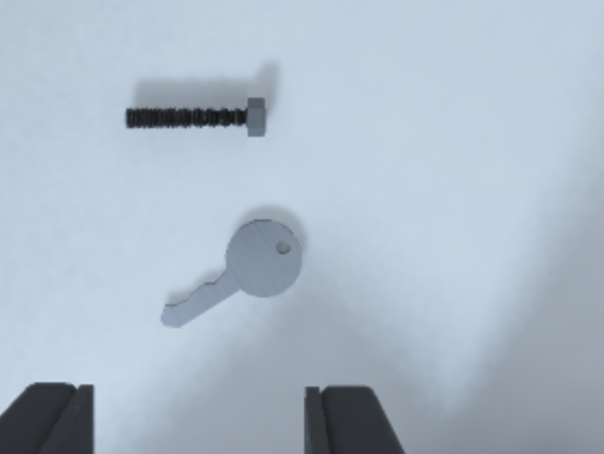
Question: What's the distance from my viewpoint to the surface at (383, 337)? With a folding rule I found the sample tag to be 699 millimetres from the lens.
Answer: 239 millimetres

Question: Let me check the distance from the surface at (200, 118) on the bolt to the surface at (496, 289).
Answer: 96 millimetres

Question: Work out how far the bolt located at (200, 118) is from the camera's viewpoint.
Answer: 217 millimetres

